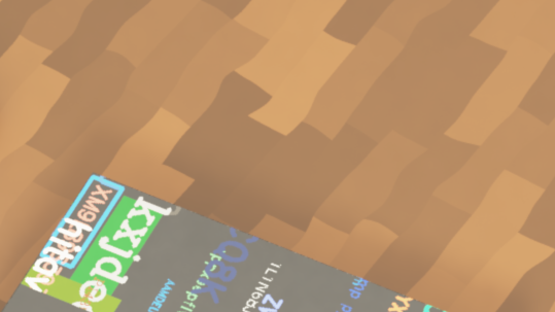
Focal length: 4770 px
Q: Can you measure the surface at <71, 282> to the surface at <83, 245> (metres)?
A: approximately 0.02 metres
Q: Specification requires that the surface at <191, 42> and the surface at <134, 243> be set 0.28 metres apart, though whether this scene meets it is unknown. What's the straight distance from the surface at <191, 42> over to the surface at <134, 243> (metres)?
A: approximately 0.14 metres
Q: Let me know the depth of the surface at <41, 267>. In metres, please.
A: approximately 2.02 metres
